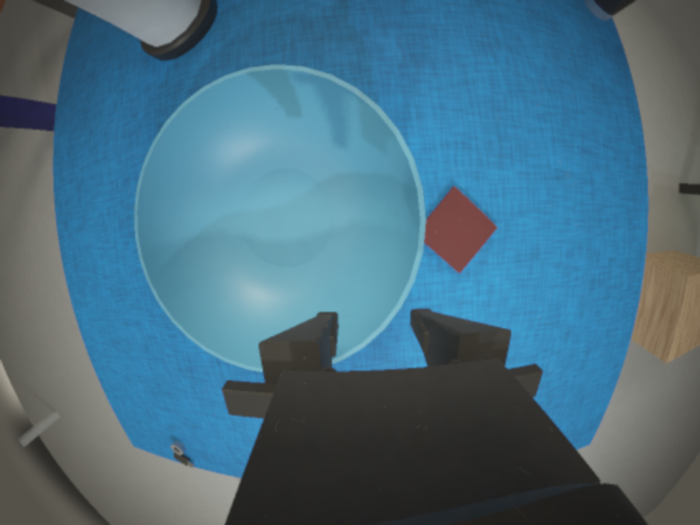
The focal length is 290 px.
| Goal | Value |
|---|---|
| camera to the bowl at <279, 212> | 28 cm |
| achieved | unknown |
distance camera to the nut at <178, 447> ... 30 cm
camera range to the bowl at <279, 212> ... 22 cm
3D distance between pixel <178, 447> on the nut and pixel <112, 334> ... 18 cm
